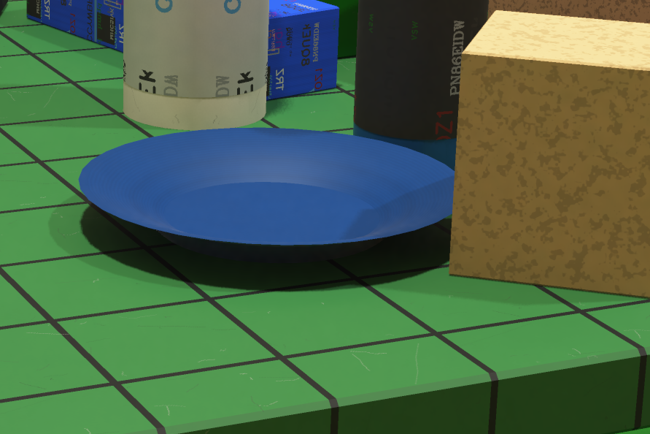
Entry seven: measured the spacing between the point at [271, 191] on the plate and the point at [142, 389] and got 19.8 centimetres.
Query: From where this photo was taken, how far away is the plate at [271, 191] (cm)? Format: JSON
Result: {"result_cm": 85.1}
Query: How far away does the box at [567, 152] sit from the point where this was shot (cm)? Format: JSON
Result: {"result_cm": 75.3}
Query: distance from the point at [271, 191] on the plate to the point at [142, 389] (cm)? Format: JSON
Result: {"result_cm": 19.8}
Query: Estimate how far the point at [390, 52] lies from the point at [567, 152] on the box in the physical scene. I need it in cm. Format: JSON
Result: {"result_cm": 14.8}
